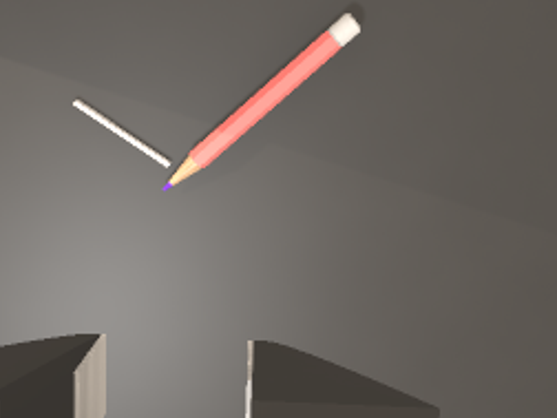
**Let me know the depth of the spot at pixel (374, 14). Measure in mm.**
Around 306 mm.

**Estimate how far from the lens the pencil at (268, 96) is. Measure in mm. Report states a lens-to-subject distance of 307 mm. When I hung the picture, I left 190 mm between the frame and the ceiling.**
The stated value is 307 mm.

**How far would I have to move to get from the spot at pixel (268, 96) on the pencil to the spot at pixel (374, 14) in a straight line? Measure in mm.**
57 mm

